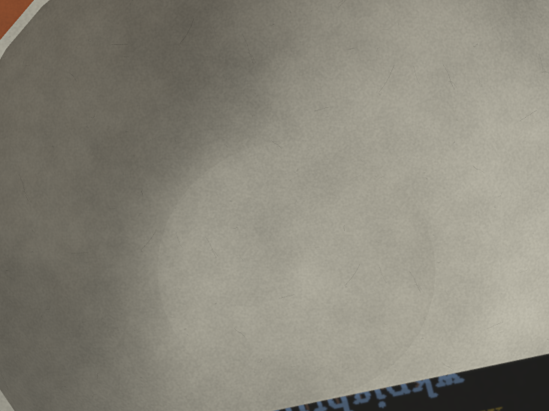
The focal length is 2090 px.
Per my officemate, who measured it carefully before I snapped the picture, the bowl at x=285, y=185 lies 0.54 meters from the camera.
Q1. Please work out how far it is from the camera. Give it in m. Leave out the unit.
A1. 0.54

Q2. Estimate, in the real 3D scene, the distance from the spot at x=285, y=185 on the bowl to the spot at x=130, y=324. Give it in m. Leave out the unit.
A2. 0.055

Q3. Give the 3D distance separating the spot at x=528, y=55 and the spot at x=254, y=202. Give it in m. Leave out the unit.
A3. 0.079

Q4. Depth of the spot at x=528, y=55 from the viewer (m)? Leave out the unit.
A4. 0.526

